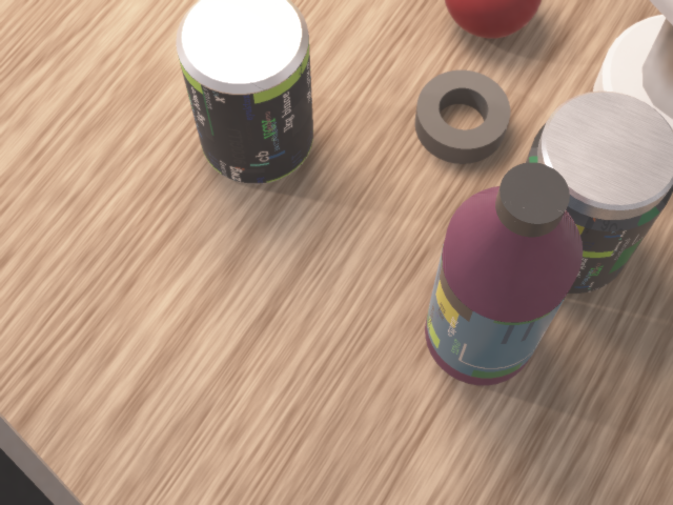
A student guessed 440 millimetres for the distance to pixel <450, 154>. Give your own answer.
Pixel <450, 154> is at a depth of 607 millimetres.
